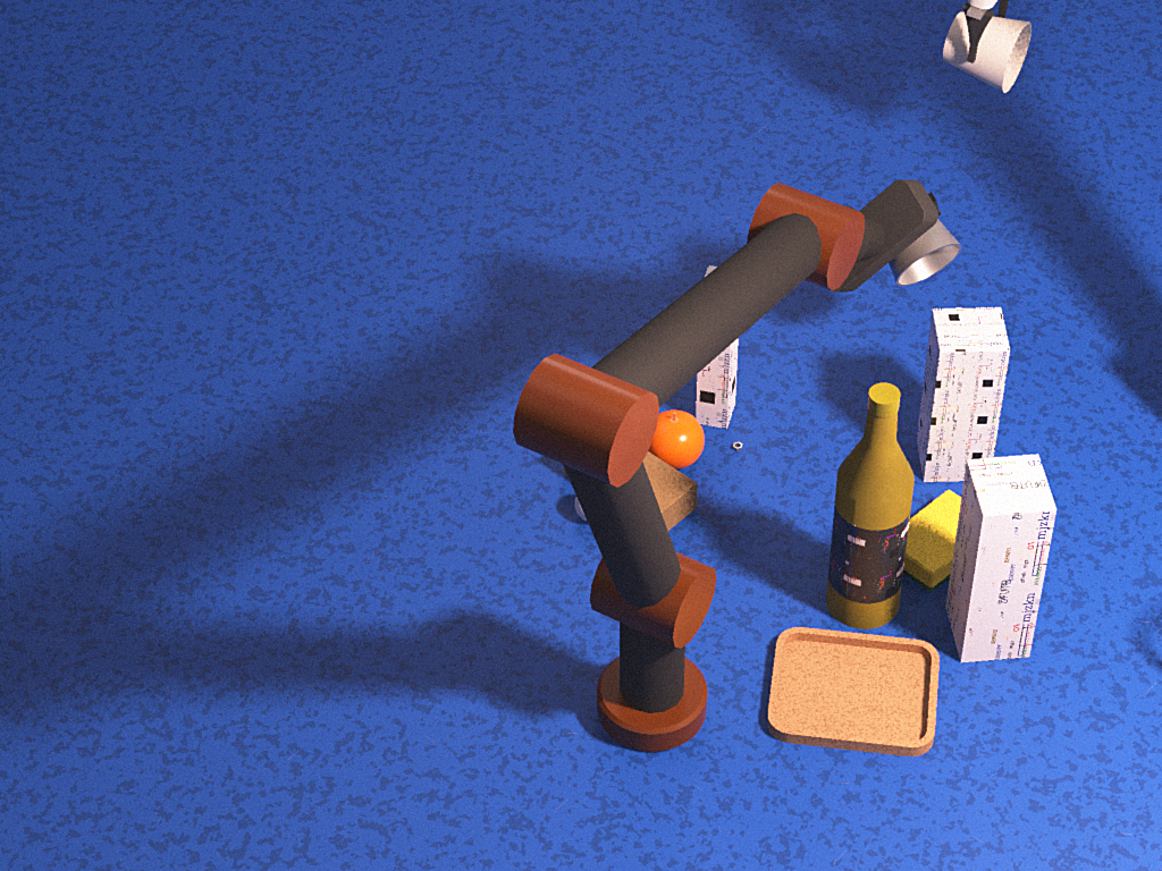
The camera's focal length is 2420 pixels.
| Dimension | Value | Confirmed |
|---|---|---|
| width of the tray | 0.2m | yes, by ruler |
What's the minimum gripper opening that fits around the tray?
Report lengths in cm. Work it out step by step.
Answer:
Real size = 20.0 cm (as stated)
So the width is 20.0 cm.
